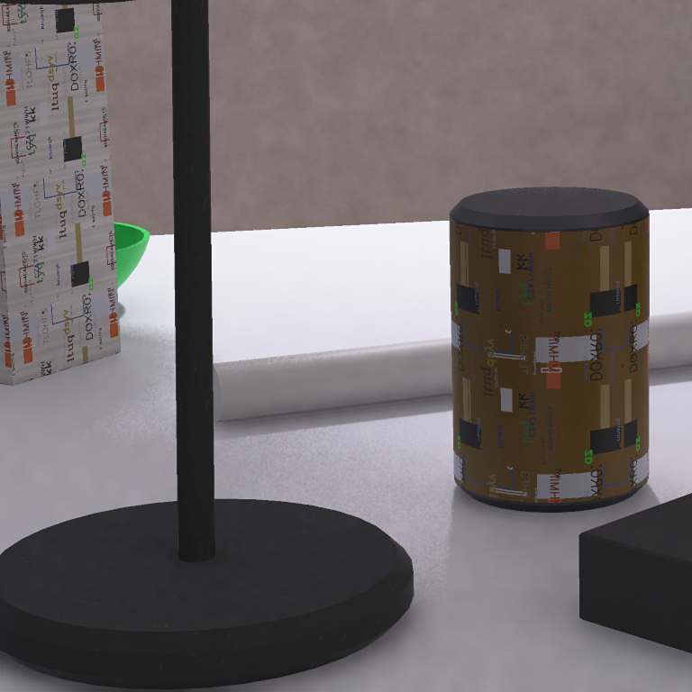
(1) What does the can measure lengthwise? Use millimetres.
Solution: 124 millimetres
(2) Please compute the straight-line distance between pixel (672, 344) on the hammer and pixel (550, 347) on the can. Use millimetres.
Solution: 222 millimetres
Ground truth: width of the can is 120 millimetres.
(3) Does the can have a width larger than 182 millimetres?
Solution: no
